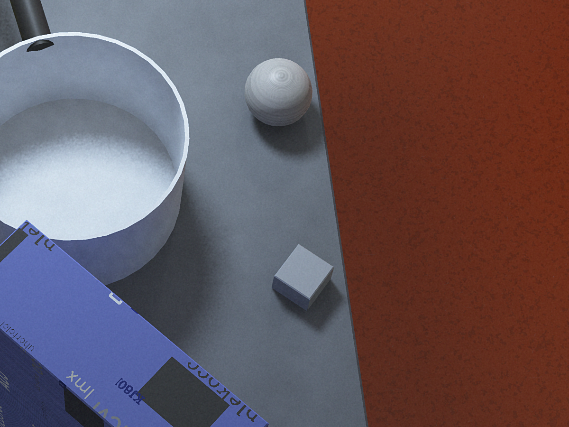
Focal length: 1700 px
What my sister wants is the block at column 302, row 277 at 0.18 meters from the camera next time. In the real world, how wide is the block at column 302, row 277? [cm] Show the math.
Depth ≈ 127.5 cm
Edges: (283, 264), (321, 290)
Size in pixels = √((321 − 283)² + (290 − 264)²) = 46 px
Actual size = depth × size in pixels / focal length = 127.5 × 46 / 1700 = 3.5 cm
